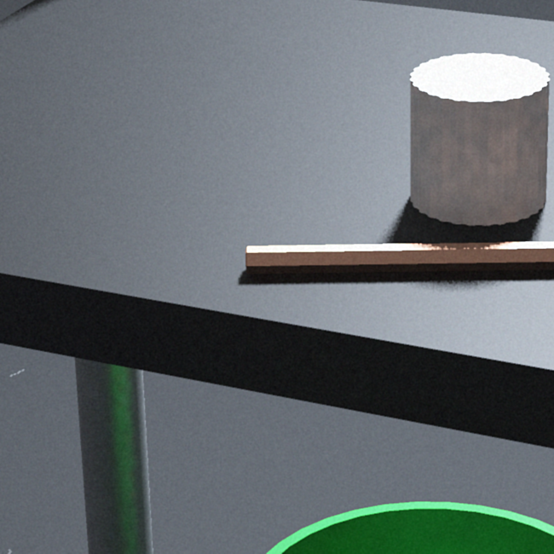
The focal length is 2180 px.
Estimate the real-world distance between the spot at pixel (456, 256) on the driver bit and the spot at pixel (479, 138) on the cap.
2.6 cm
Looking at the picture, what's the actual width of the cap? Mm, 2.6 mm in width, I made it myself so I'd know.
About 2.6 cm, going by the photo. Is 2.6 mm a typo?
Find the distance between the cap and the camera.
40.4 cm
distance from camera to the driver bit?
39.2 cm
